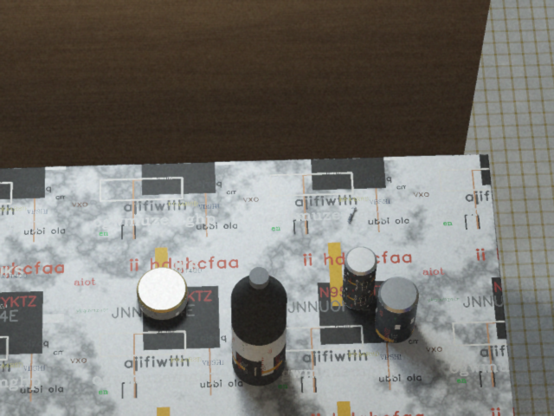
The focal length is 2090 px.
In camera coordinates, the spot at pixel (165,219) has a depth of 3.57 metres.
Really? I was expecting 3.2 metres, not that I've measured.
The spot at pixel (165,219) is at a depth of 3.57 metres.
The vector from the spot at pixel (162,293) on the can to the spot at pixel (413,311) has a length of 0.42 metres.
